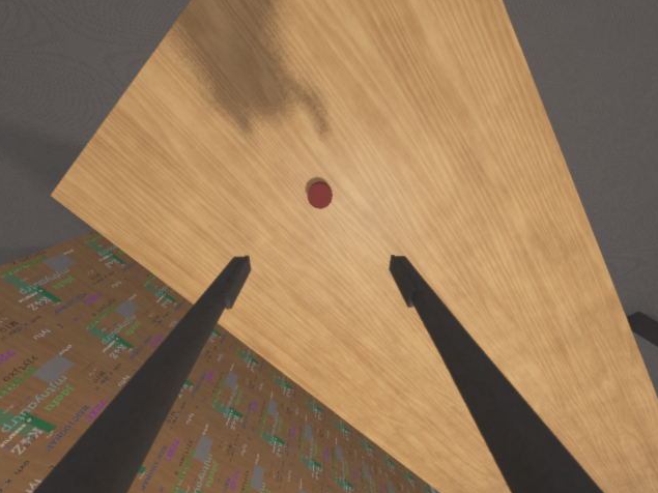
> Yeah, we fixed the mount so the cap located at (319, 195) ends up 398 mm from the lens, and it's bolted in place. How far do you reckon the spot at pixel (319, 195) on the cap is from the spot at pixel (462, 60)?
It comes to 290 mm.
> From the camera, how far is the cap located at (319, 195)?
From what you told me, 398 mm.
